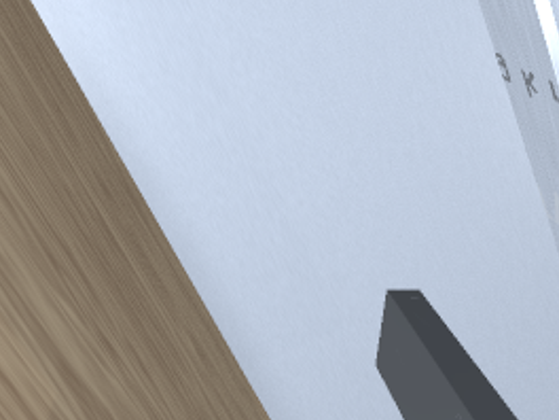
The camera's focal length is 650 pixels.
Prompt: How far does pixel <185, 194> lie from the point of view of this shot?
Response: Approximately 0.849 m.

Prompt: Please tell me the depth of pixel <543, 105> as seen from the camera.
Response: Approximately 0.181 m.

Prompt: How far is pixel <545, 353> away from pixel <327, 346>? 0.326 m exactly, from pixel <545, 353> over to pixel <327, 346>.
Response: 0.326 m.

